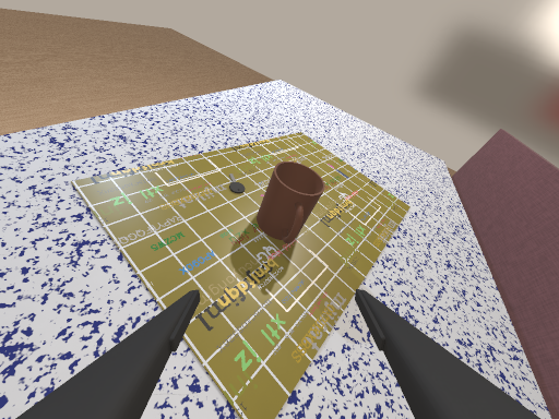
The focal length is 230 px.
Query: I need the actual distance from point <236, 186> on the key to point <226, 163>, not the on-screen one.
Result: Approx. 8 cm
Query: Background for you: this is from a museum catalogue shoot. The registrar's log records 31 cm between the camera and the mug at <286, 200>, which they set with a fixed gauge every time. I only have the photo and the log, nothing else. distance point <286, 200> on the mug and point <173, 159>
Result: Approx. 25 cm
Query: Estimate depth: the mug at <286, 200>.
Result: 31 cm
